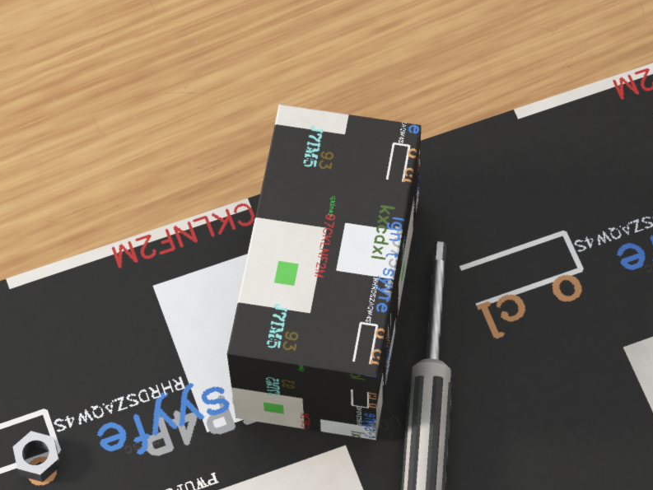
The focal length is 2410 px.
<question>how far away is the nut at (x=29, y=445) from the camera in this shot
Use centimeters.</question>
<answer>112.6</answer>
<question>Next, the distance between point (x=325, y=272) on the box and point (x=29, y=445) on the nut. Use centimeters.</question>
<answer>16.6</answer>
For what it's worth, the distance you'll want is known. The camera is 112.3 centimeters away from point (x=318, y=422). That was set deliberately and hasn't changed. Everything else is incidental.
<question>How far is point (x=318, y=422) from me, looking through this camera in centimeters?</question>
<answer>112.3</answer>
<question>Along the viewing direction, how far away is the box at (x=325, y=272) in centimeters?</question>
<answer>108.2</answer>
